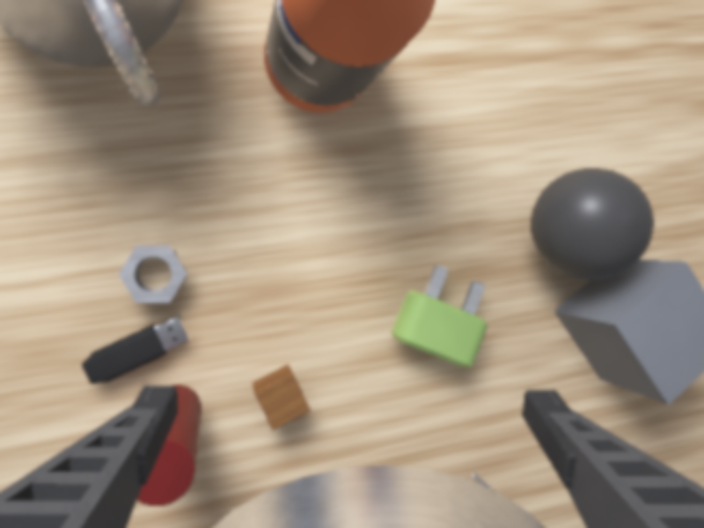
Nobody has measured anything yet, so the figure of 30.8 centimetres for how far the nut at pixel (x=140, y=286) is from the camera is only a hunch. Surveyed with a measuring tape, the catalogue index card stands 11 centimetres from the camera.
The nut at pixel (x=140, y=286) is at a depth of 25 centimetres.
